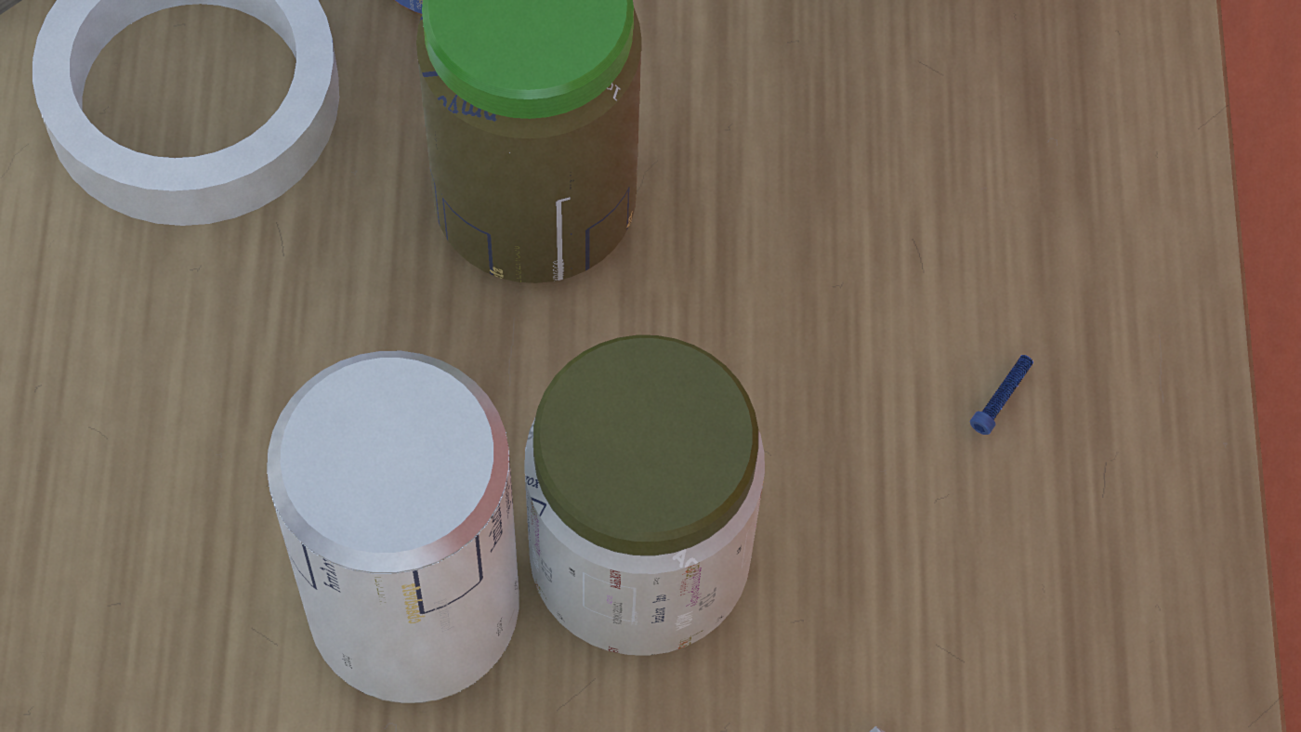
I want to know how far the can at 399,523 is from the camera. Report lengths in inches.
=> 27.3 in
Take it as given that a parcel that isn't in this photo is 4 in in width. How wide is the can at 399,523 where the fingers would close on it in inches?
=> 2.5 in
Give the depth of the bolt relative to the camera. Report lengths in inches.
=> 33.1 in
